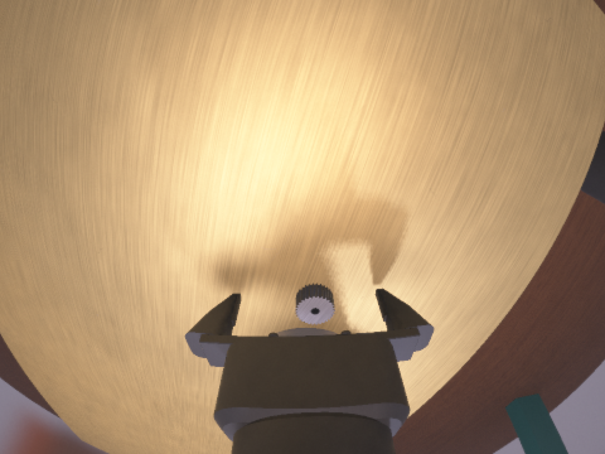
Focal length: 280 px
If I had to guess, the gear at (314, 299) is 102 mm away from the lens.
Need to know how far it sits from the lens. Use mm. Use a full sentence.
Measured from the camera, the gear at (314, 299) is 167 mm away.
